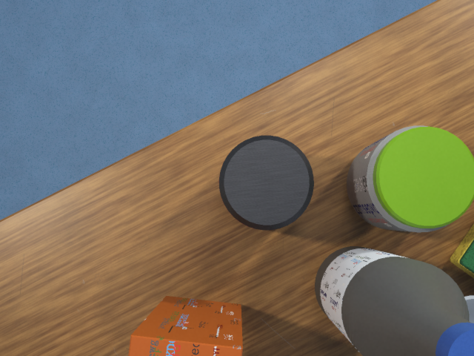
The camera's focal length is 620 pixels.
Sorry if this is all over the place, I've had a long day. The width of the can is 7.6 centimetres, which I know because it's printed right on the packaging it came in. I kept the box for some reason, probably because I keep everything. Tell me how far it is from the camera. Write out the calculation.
True size ≈ 7.6 cm (as stated)
Edges: (219, 182), (313, 182)
Size in the image = 313 − 219 = 94 px
Depth = focal length × true size / size in the image = 620 × 7.6 / 94 = 50.1 cm
